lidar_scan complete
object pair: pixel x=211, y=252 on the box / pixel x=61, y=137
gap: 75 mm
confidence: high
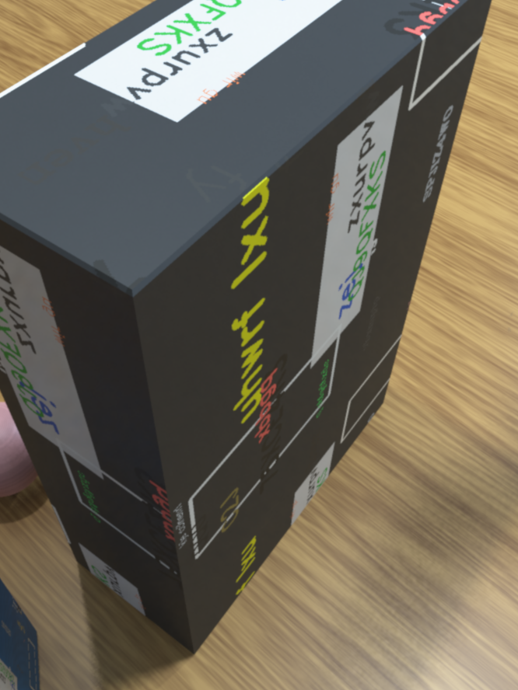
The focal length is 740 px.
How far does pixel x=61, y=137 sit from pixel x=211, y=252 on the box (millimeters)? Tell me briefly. The direct distance between pixel x=211, y=252 on the box and pixel x=61, y=137 works out to 75 millimetres.
